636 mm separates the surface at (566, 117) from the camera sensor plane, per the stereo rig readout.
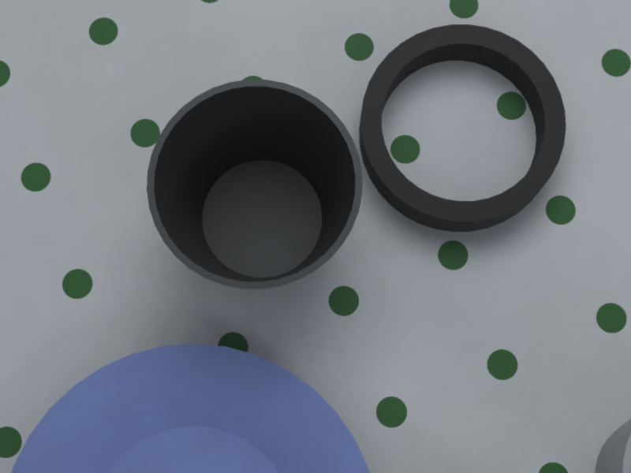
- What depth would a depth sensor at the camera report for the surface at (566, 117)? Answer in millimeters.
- 636 mm.
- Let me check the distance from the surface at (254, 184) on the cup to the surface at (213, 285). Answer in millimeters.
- Approximately 56 mm.
